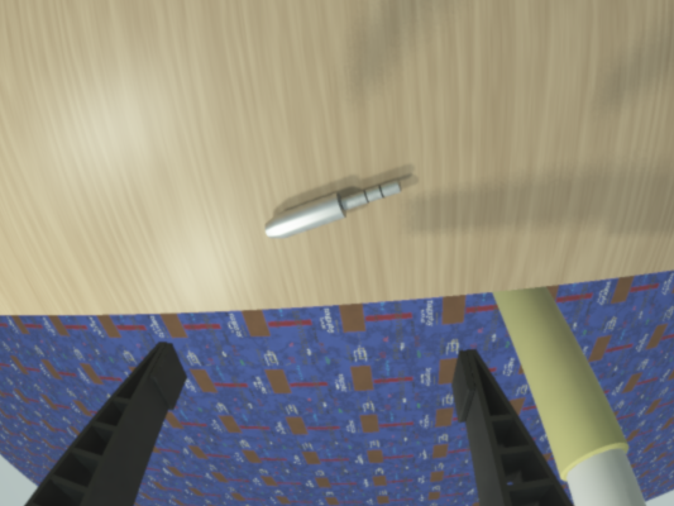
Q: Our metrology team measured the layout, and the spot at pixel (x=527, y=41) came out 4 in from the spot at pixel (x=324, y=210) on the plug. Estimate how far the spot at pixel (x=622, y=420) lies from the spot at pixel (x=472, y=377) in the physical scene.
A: 74 in
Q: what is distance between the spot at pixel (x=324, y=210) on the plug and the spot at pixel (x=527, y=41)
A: 4 in
